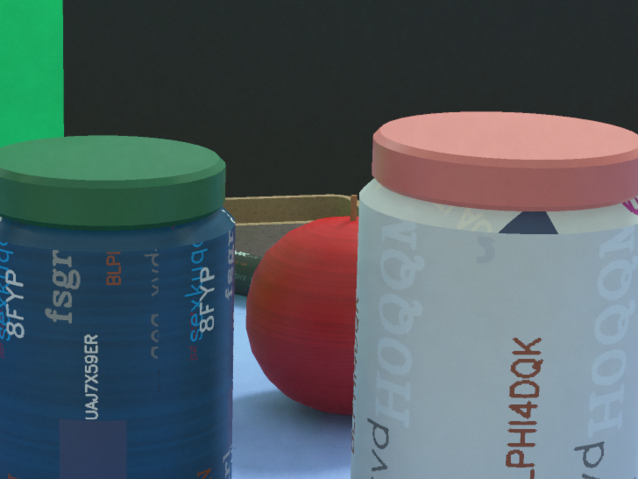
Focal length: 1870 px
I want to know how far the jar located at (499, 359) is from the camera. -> 0.529 meters
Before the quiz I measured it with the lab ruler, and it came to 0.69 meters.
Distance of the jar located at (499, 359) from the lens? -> 0.69 meters
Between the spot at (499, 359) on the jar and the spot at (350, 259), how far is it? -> 0.253 meters
